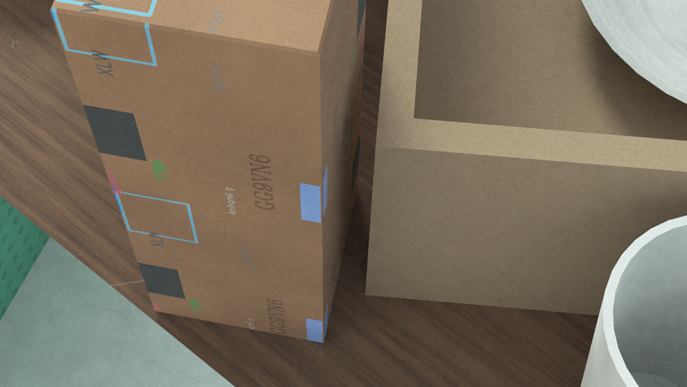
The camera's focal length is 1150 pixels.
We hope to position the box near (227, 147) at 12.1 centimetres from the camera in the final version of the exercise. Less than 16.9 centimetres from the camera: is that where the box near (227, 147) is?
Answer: nope
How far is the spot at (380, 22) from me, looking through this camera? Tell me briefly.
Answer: 53.7 centimetres.
